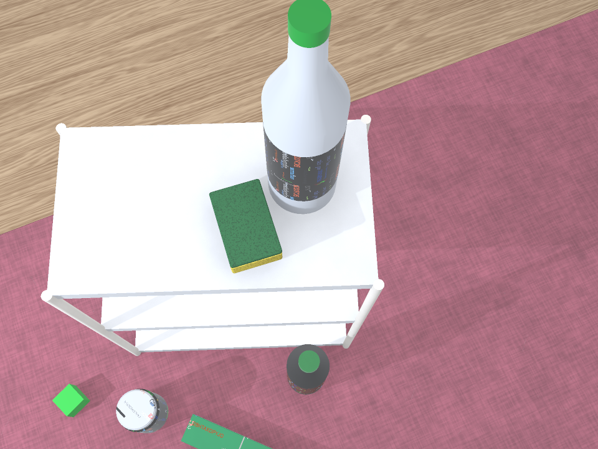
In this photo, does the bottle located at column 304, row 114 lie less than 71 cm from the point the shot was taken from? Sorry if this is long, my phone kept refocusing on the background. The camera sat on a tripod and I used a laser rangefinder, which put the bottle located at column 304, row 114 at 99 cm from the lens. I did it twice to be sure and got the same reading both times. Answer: No.
